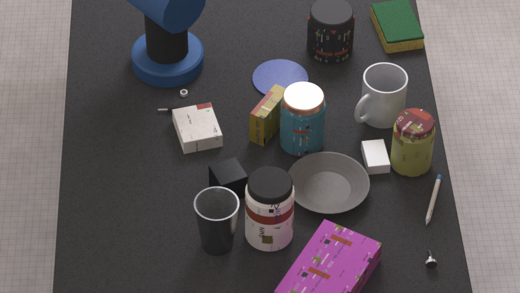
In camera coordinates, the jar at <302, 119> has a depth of 2.35 meters.
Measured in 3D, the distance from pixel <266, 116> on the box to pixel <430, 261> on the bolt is 0.38 meters.
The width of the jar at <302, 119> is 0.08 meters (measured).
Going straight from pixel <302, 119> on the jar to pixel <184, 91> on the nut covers 0.3 meters.
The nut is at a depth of 2.67 meters.
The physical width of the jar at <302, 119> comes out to 0.08 meters.
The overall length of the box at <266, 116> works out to 0.1 meters.
